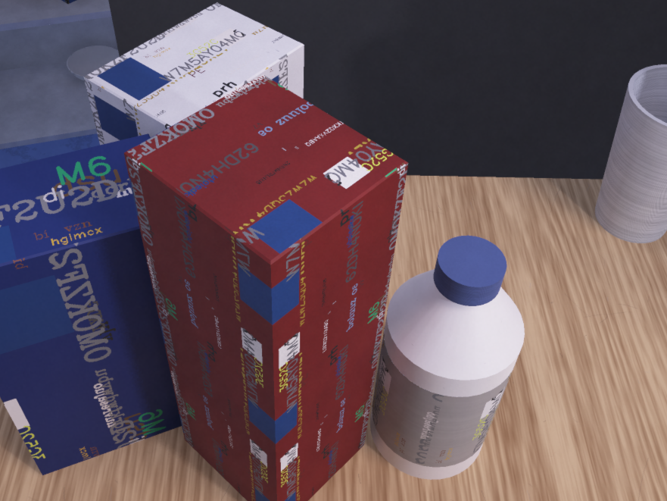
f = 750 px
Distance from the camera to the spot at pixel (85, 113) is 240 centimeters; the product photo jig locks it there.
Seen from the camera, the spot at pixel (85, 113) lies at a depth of 240 centimeters.
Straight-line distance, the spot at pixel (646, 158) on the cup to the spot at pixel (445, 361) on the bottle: 29.7 centimeters.
